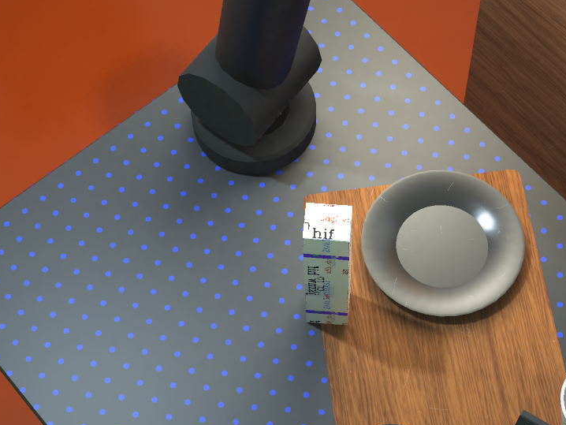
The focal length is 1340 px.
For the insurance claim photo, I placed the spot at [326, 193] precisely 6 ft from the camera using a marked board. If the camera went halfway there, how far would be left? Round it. That would be 3 ft.
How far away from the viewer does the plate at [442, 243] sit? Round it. 6 ft from the camera.
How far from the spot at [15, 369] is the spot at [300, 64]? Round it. 2 ft
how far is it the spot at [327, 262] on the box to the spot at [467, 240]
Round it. Straight line: 1 ft.
